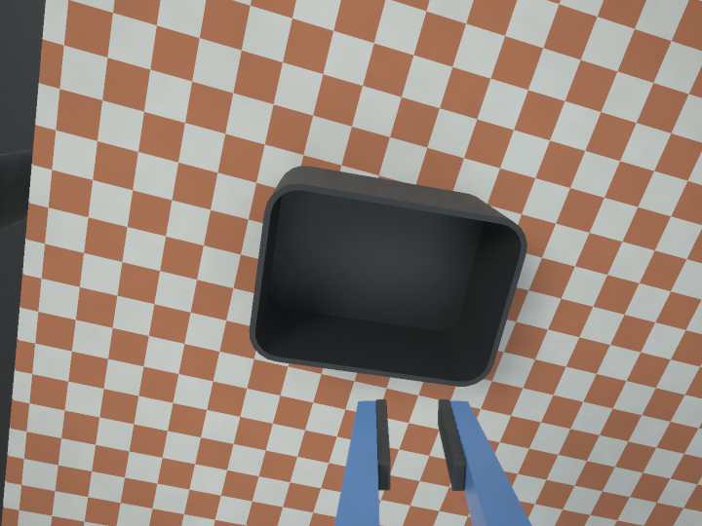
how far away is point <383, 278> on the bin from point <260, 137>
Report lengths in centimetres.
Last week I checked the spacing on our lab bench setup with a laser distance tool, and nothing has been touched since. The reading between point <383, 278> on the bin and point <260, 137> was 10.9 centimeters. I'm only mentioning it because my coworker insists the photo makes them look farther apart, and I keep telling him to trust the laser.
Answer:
10.9
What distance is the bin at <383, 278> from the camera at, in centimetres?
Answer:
30.9
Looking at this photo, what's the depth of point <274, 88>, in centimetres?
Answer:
27.6
